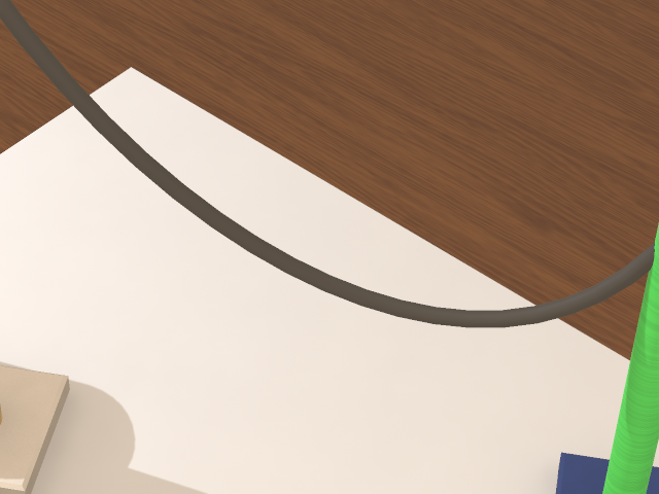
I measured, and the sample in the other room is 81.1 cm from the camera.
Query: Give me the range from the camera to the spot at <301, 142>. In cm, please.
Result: 219.4 cm
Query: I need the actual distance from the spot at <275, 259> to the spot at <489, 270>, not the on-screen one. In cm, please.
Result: 123 cm
